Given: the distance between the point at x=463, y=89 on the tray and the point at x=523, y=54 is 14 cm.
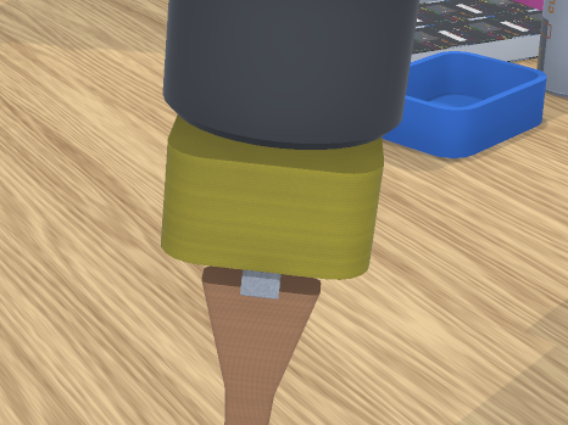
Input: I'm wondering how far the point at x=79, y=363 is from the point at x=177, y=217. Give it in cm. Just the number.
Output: 34.3
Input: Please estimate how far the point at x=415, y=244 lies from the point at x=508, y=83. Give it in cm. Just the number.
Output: 29.9
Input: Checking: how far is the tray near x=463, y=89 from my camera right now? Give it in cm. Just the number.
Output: 109.9
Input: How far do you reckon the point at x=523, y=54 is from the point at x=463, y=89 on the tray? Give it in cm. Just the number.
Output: 14
